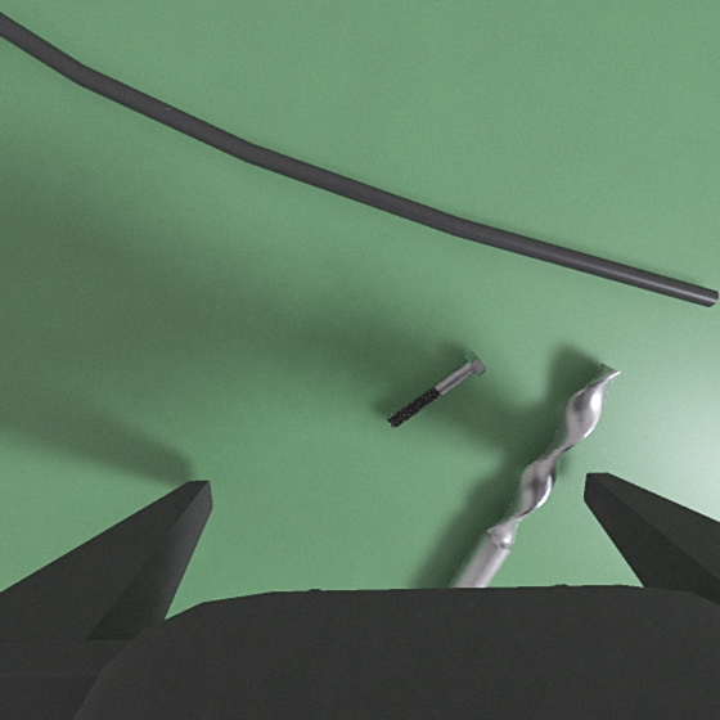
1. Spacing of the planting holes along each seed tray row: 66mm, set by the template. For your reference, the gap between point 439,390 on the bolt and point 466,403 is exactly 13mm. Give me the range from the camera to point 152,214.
approximately 132mm
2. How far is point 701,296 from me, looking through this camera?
approximately 134mm
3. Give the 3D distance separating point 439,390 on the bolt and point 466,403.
13mm
